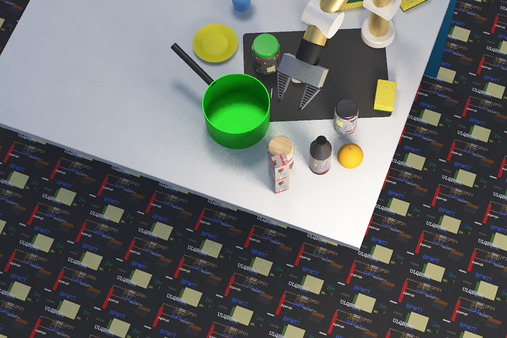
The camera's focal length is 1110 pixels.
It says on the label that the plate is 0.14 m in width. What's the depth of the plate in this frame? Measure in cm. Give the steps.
Physical size ≈ 14.0 cm, as given
Endpoints: (193, 42), (237, 42)
Apparent size = 237 - 193 = 44 px
Distance = focal length · physical size / apparent size = 1110 · 14.0 / 44 = 353.2 cm
